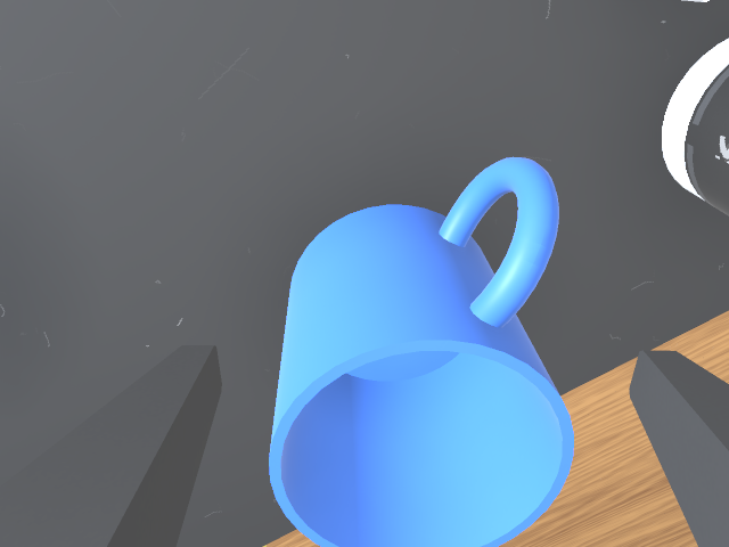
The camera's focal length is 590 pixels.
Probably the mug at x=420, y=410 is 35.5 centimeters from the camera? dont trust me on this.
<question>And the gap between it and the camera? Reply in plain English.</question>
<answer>The range from the camera to the mug at x=420, y=410 is 22.5 centimeters.</answer>
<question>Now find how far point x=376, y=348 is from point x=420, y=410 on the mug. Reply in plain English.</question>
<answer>Measured point to point, point x=420, y=410 on the mug and point x=376, y=348 are 9.8 centimeters apart.</answer>
